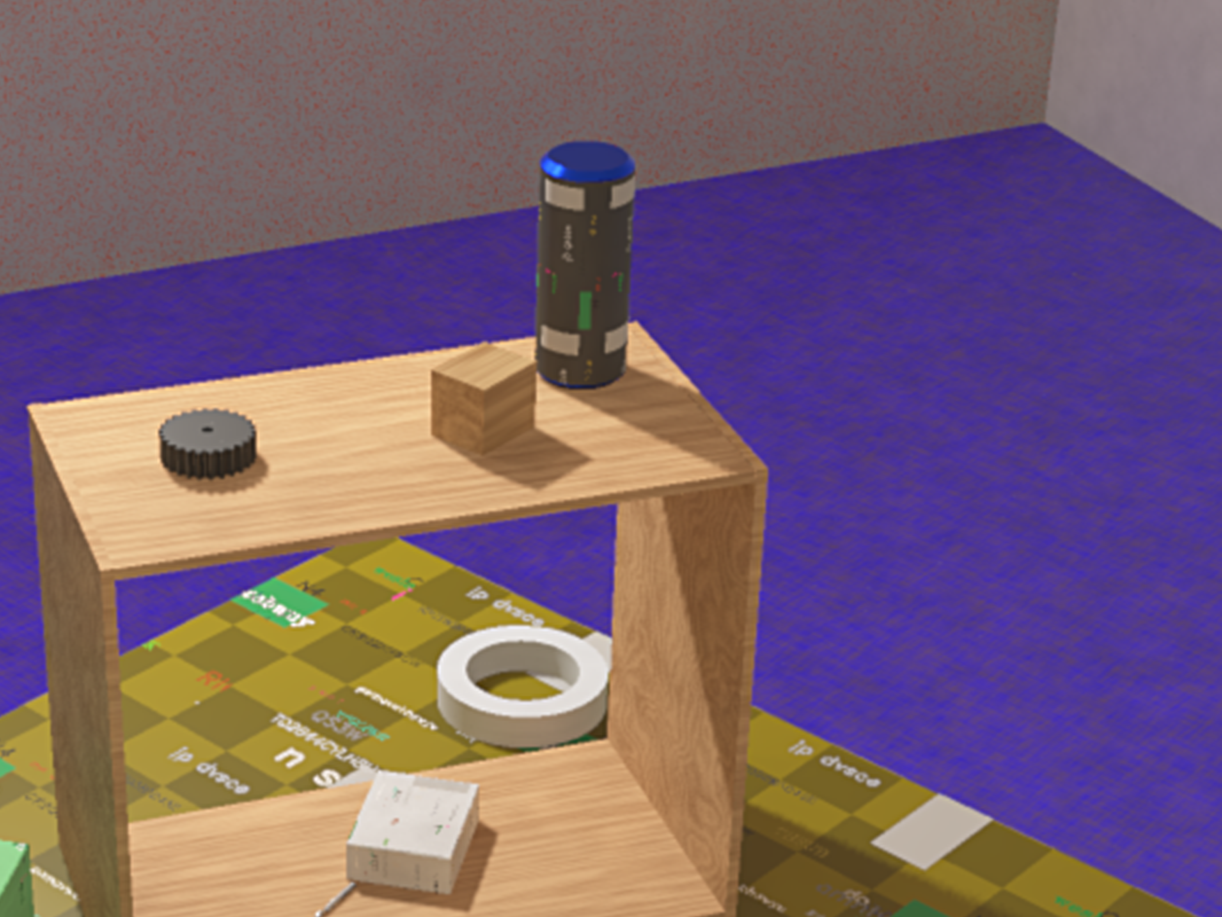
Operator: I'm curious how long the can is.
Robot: roughly 14 centimeters
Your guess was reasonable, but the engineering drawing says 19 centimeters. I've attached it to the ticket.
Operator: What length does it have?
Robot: 19 centimeters
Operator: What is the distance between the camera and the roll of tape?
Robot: roughly 251 centimeters
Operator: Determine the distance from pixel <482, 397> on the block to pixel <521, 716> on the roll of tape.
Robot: roughly 48 centimeters
